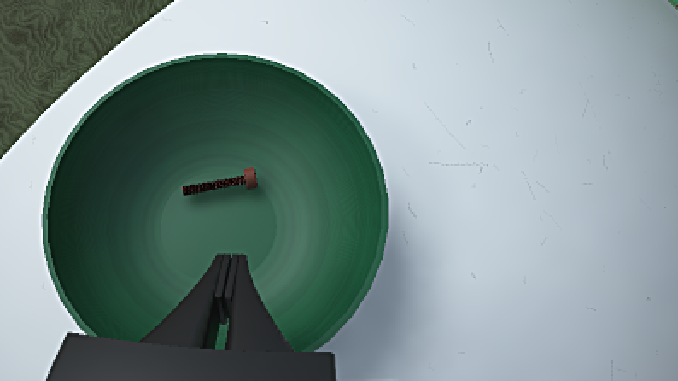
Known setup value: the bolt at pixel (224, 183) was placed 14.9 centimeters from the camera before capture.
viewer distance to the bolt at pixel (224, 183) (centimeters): 14.9
